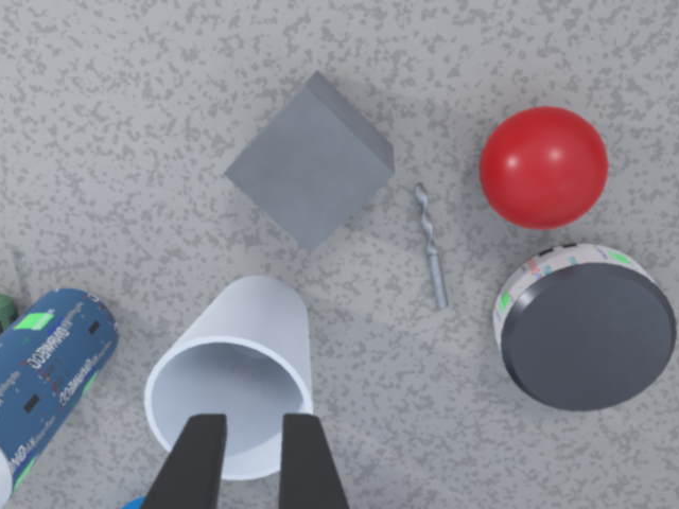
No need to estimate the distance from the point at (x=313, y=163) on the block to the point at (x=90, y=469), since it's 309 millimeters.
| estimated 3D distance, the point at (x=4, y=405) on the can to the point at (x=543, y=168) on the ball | 284 millimeters |
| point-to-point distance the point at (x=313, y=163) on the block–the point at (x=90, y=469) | 309 millimeters |
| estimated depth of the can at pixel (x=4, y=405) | 328 millimeters |
